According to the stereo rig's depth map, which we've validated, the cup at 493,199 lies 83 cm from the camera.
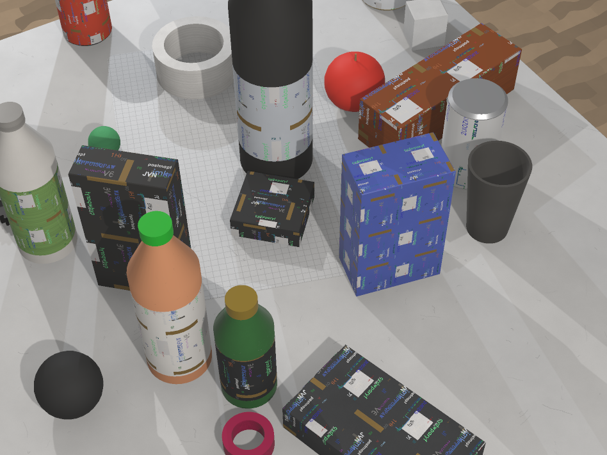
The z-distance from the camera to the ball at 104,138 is 93 cm.
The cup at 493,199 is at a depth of 83 cm.
